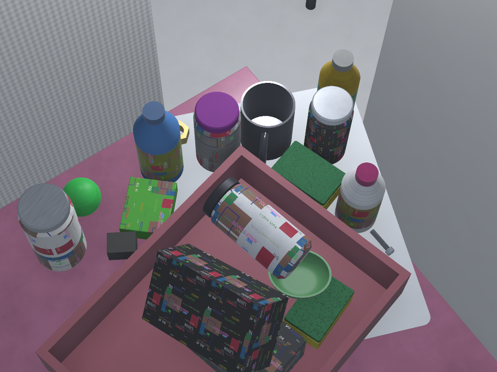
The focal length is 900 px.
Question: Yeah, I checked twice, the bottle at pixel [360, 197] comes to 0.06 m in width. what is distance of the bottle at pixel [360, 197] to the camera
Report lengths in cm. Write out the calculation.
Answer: Real size ≈ 6.0 cm (as stated)
Endpoints: (339, 190), (381, 203)
Size in the image = sqrt((381 - 339)^2 + (203 - 190)^2) = 44 px
Depth = focal length * real size / size in the image = 900 * 6.0 / 44 = 122.7 cm
